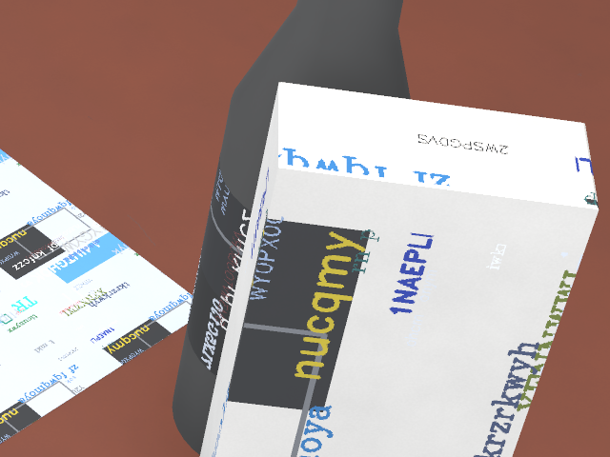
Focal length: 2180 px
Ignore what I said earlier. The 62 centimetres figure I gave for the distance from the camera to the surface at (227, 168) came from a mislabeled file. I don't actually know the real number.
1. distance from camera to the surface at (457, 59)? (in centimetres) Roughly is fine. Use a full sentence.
The distance between the lens and the surface at (457, 59) is 97 centimetres.
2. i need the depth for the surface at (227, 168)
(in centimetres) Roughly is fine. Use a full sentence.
The z-distance from the camera to the surface at (227, 168) is 69 centimetres.
